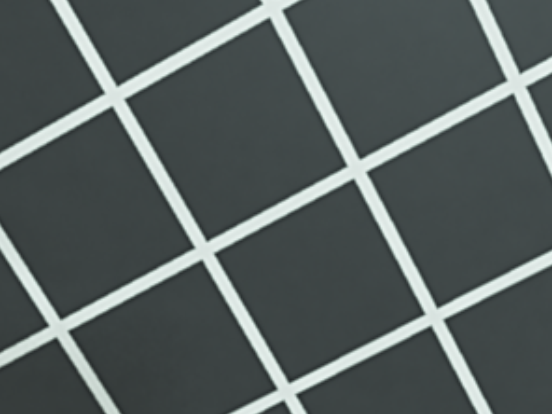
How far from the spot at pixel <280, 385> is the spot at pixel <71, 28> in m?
0.08 m
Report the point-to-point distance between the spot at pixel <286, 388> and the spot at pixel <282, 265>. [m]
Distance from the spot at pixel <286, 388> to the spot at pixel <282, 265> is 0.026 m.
0.026 m
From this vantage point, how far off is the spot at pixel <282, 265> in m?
0.135 m
